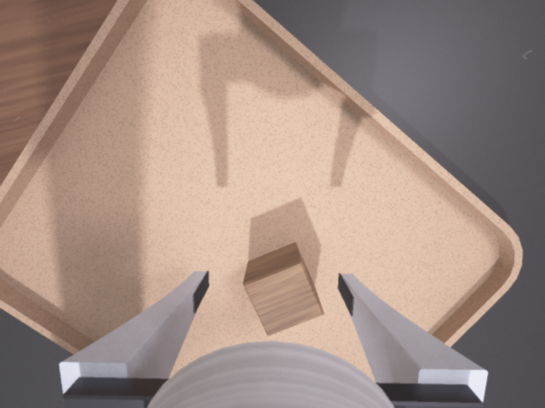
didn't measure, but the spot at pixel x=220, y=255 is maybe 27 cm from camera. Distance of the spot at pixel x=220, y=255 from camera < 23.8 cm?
Yes
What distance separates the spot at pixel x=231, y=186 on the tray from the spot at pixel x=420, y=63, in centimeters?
That's roughly 15.3 cm.
